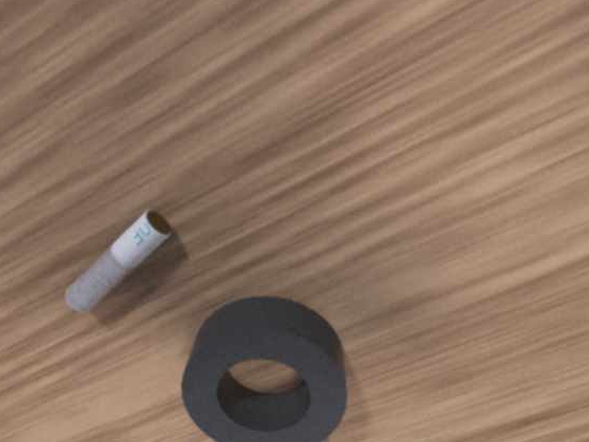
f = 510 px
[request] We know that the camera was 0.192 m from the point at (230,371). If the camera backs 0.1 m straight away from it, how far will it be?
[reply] 0.292 m
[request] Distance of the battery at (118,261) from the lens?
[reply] 0.162 m
